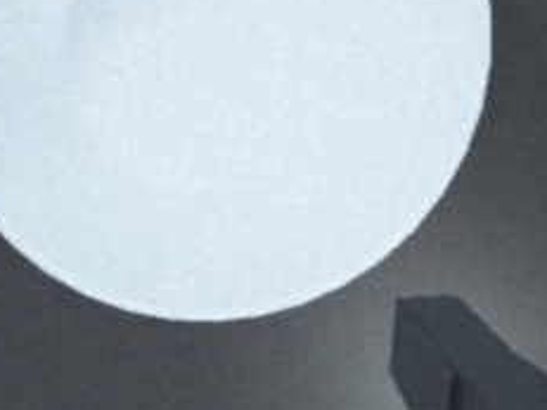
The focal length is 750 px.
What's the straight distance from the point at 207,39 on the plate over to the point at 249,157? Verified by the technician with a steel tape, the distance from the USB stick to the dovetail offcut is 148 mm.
39 mm
